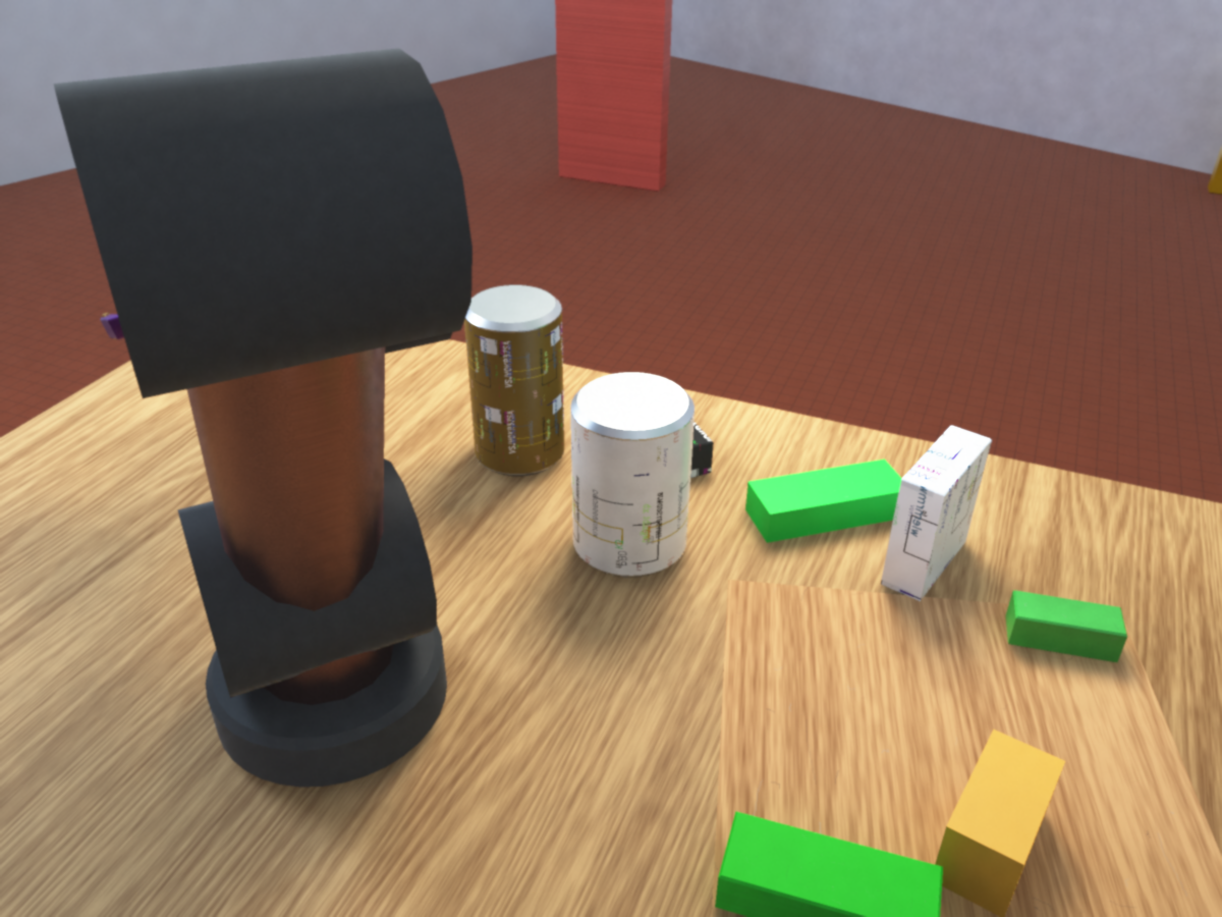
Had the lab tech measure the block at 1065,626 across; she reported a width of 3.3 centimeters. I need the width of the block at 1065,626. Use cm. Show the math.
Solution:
True span ~ 3.3 cm (given)
No estimate is needed, so the answer is 3.3 cm.
